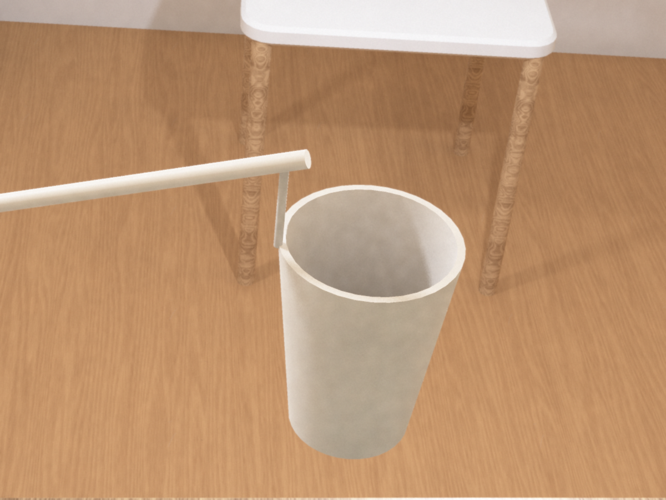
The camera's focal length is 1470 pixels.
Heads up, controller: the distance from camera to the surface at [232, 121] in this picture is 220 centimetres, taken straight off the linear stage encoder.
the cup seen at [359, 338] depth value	45 centimetres
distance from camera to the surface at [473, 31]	170 centimetres
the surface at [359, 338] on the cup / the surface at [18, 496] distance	122 centimetres
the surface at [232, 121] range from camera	220 centimetres
